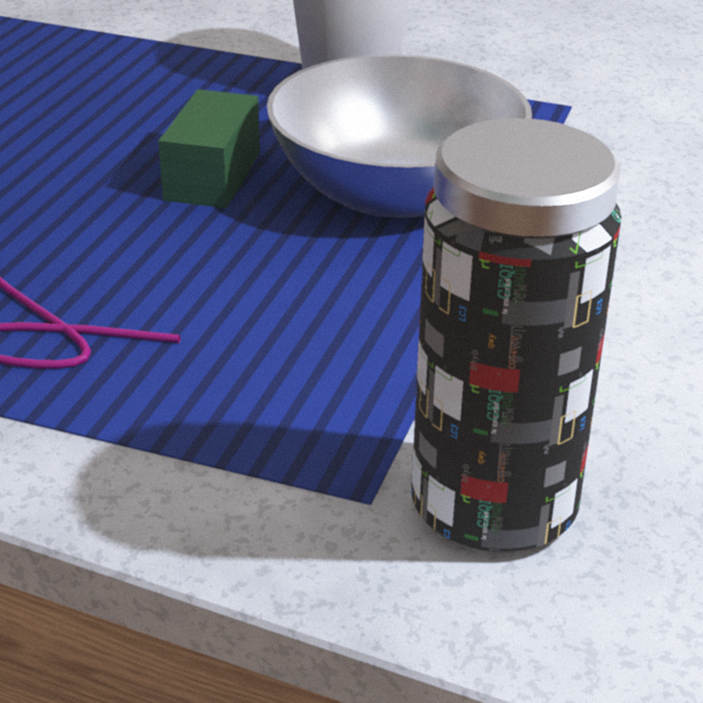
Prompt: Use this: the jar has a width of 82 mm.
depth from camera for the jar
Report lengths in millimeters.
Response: 565 mm

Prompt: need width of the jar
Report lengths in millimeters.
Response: 82 mm

